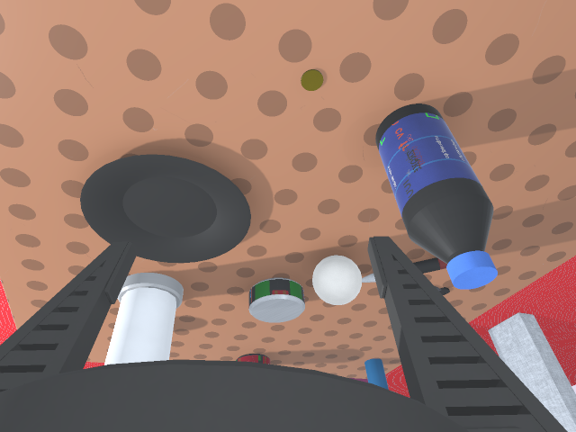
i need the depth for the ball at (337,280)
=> 47.7 cm
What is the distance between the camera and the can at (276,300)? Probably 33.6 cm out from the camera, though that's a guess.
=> 53.7 cm
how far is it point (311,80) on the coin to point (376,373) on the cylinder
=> 70.3 cm
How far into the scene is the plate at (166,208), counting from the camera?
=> 42.3 cm
